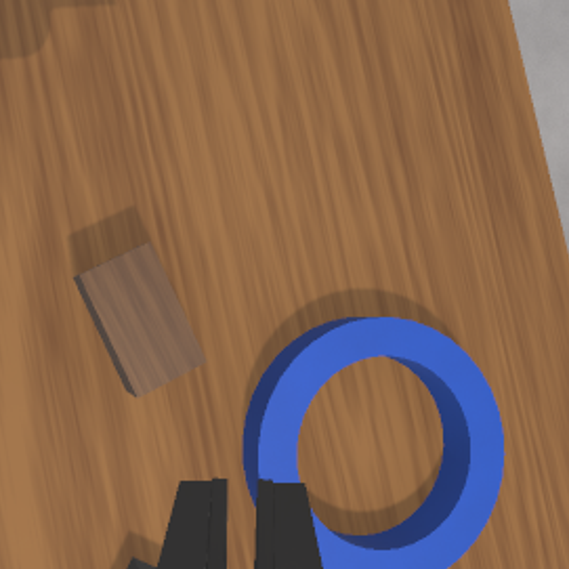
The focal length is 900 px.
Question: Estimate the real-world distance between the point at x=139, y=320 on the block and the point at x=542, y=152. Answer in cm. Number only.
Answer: 21.3

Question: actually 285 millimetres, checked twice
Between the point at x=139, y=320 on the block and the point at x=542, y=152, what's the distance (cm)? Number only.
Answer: 28.5

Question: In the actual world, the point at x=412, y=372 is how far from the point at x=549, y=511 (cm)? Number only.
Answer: 12.1

